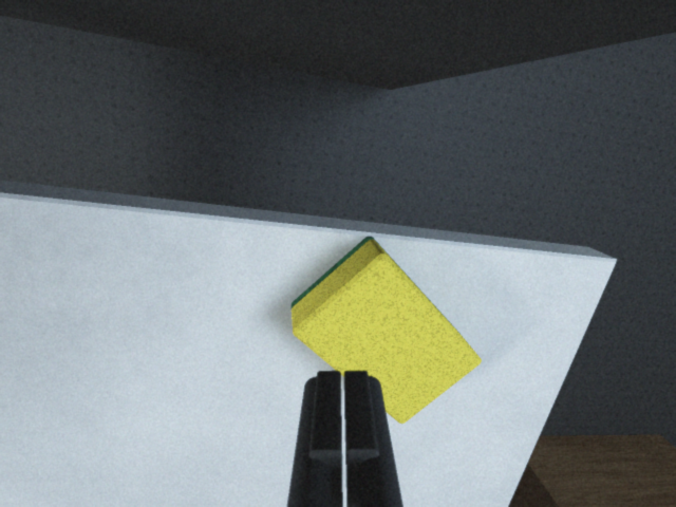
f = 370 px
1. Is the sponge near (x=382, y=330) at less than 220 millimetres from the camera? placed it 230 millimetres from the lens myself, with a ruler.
No
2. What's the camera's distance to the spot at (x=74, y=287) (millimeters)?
228 millimetres
